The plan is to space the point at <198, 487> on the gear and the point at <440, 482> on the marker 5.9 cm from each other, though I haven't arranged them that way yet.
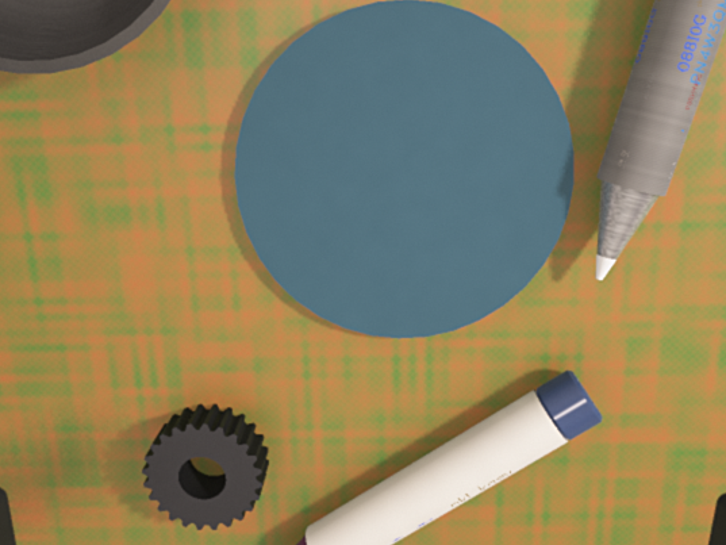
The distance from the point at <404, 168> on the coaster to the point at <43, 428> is 13.8 cm.
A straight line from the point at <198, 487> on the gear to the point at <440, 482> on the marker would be 7.4 cm long.
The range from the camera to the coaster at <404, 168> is 19.9 cm.
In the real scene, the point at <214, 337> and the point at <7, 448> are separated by 7.7 cm, point to point.
